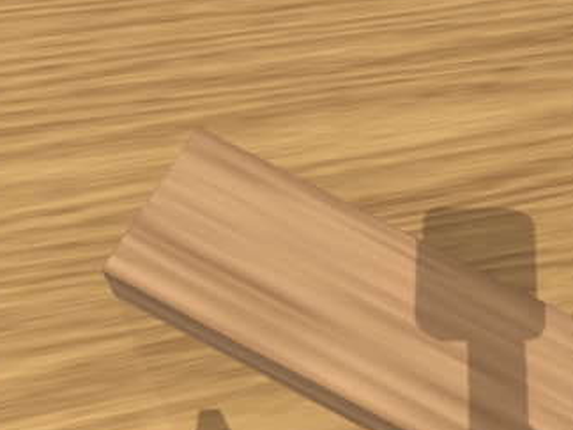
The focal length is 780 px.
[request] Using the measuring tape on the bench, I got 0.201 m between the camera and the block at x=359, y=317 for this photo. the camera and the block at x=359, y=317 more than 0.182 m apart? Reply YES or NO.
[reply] YES
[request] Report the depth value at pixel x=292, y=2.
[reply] 0.269 m.
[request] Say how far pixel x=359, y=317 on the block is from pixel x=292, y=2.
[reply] Straight line: 0.122 m.
